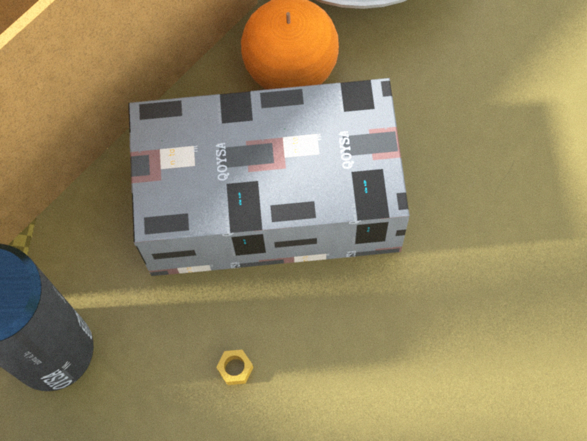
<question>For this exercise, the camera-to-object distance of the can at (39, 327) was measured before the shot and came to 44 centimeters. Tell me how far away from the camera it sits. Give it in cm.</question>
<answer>44</answer>
